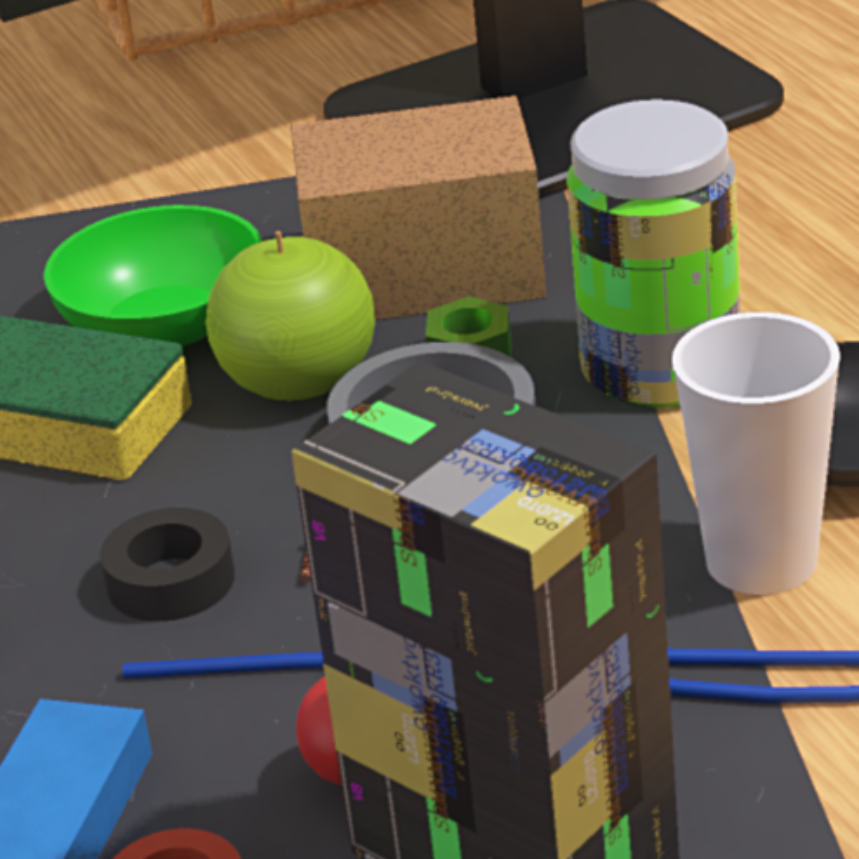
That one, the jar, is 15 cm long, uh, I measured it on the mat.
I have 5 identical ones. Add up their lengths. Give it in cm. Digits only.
75
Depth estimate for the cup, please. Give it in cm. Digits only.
109.8
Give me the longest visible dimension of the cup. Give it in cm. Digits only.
12.5
